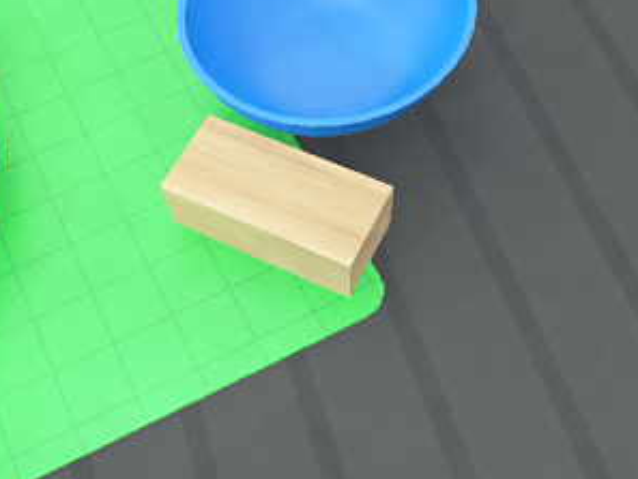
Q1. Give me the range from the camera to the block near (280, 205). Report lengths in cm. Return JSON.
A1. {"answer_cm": 25.8}

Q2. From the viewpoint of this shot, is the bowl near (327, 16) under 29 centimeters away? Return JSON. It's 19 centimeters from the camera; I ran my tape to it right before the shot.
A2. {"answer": true}

